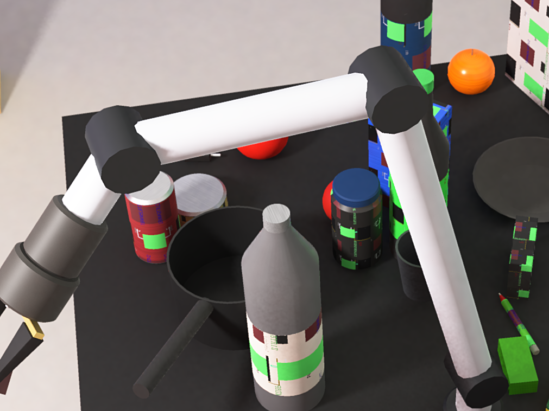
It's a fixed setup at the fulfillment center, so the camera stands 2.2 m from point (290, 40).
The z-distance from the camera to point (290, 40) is 2.2 m.
